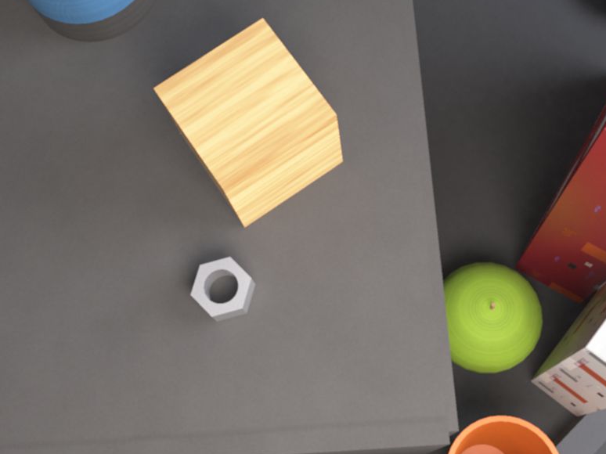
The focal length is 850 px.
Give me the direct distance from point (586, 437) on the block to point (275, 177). 374 mm
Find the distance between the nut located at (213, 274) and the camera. 307 mm
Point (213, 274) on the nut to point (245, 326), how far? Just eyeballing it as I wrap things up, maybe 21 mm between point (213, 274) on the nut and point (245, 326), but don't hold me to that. 22 mm
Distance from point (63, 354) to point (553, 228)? 318 mm
